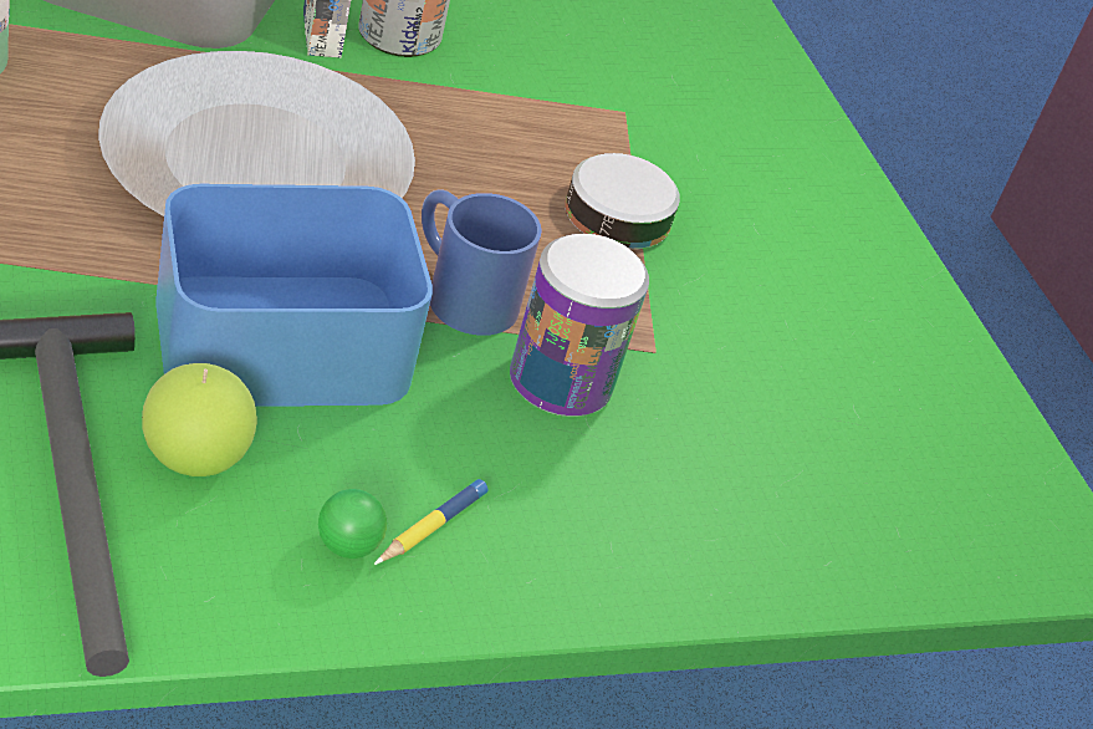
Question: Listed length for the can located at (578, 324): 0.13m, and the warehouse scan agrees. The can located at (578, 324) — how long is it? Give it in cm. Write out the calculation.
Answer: Physical size = 13.0 cm (your figure)
No estimate is needed, so the answer is 13.0 cm.
